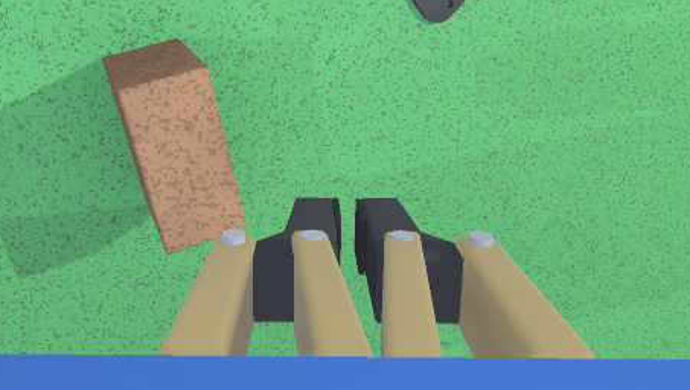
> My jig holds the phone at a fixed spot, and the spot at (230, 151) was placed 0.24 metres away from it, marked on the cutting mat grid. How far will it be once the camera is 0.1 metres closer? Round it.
0.14 metres
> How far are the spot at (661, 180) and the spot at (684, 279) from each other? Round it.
0.07 metres
